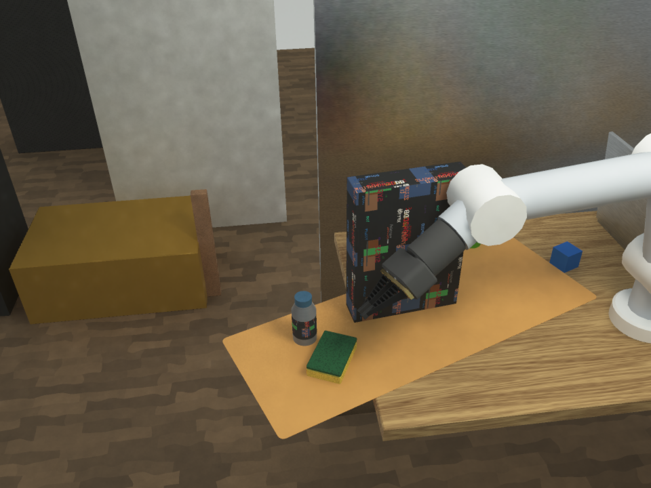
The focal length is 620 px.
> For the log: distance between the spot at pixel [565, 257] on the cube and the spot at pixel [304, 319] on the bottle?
~22.1 inches
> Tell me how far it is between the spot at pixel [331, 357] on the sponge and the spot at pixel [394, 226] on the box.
9.7 inches
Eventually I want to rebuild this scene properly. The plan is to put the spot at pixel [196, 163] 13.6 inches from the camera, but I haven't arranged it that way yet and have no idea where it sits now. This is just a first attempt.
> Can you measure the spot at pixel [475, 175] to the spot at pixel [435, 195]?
Just about 3.2 inches.
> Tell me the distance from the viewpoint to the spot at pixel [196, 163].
112.1 inches from the camera.
